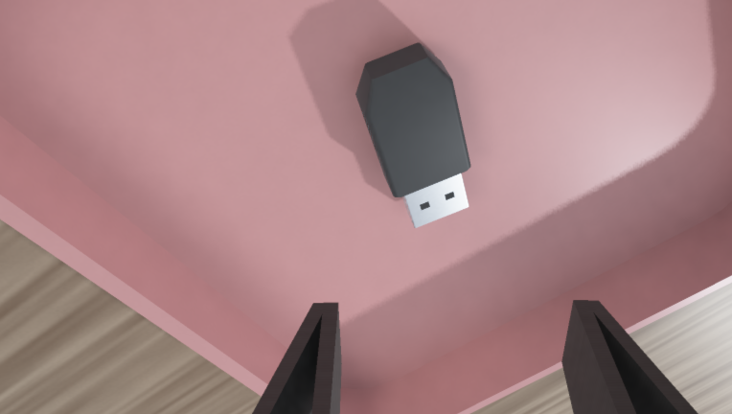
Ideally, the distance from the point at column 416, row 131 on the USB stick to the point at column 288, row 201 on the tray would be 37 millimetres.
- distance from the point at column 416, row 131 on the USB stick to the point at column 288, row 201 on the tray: 30 millimetres
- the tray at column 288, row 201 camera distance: 144 millimetres
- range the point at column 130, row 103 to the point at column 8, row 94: 18 millimetres
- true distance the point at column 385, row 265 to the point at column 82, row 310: 65 millimetres
